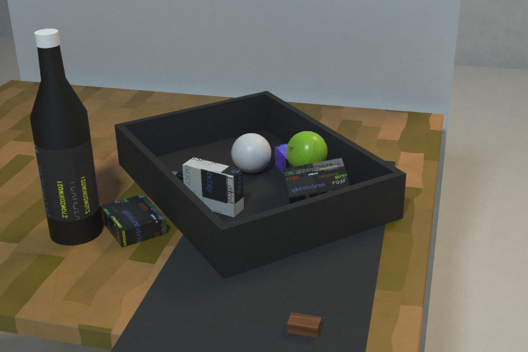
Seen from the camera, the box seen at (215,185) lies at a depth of 109 cm.
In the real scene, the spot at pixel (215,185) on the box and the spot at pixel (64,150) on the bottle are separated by 23 cm, point to point.
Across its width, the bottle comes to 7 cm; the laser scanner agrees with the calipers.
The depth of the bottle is 93 cm.
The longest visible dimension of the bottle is 29 cm.
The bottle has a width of 7 cm.
